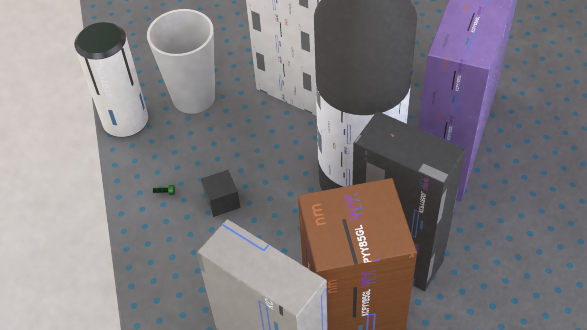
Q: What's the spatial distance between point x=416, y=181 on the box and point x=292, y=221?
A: roughly 212 mm
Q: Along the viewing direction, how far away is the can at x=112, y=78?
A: Roughly 858 mm.
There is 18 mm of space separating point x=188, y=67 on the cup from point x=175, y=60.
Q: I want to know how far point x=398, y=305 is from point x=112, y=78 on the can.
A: Straight line: 381 mm.
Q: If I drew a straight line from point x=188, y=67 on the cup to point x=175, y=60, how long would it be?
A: No need to estimate: it's 18 mm.
